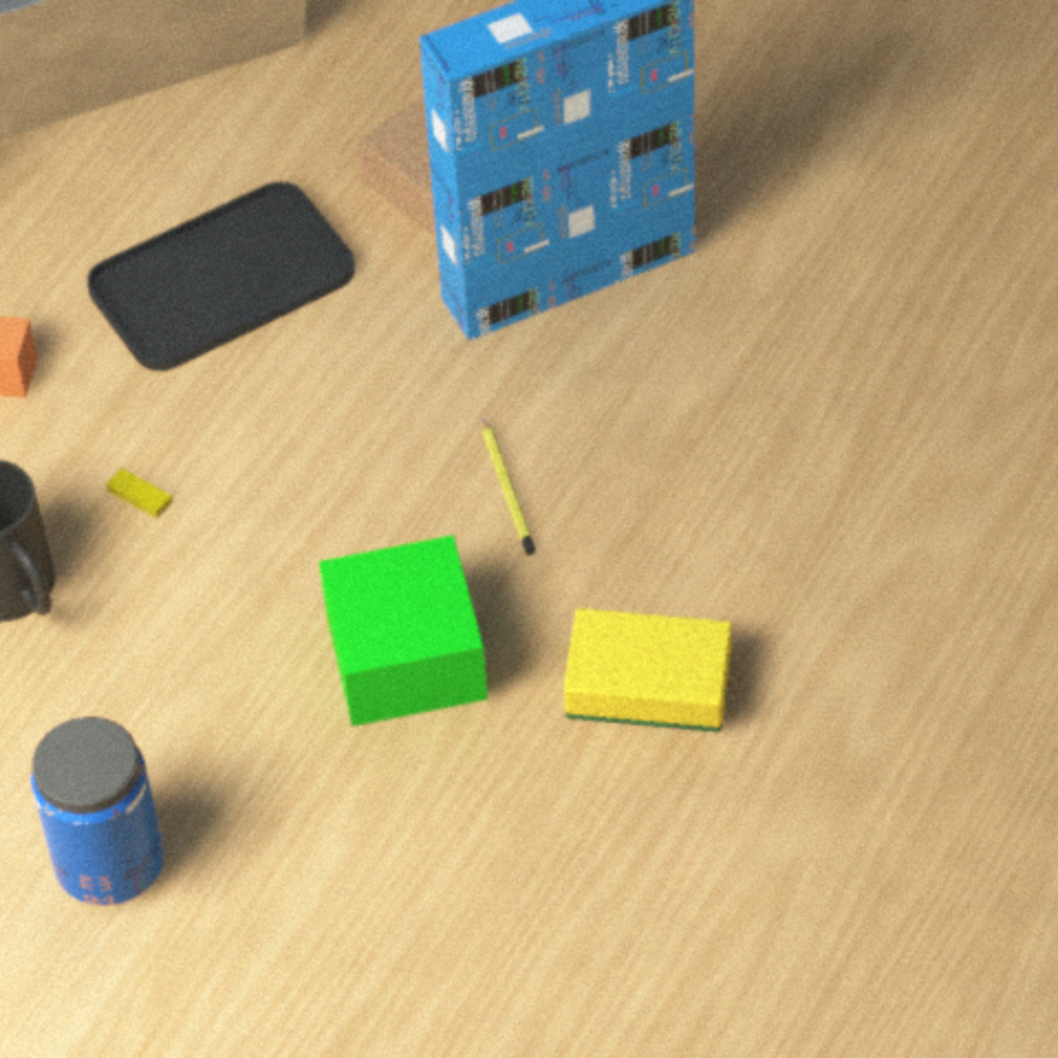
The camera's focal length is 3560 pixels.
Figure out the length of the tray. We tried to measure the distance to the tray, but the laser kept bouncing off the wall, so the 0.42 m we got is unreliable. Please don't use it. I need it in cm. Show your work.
Distance from the camera ≈ 283.9 cm
Opposite edges: (112, 327), (328, 223)
Span in pixels = √((328 - 112)² + (327 - 223)²) = 240 px
Actual span = distance from the camera · span in pixels / focal length = 283.9 · 240 / 3560 = 19.1 cm
